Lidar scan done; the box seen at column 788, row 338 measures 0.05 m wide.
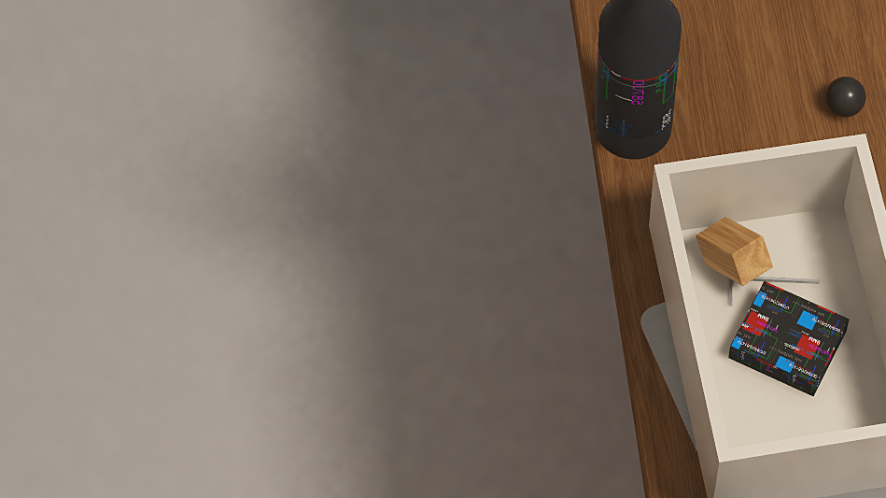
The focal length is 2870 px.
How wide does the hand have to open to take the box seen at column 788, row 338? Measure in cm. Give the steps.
True size = 5.0 cm (from the question)
There's nothing to calculate: the width is 5.0 cm.
